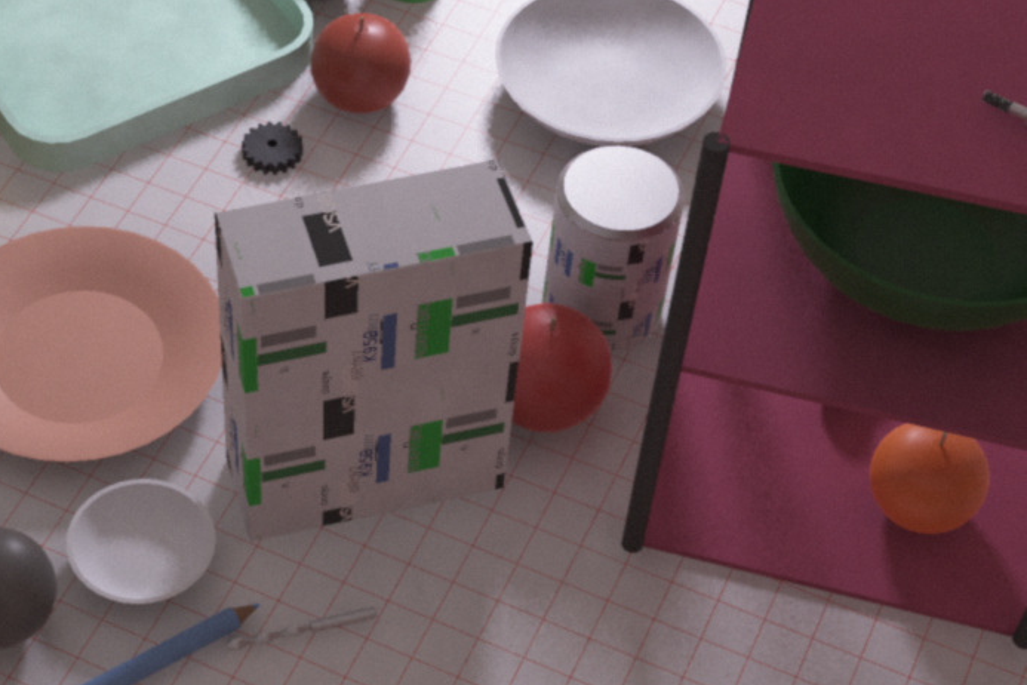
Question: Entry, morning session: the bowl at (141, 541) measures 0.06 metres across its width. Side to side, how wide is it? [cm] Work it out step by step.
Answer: Physical size = 6.0 cm (given)
There's nothing to calculate: the width is 6.0 cm.
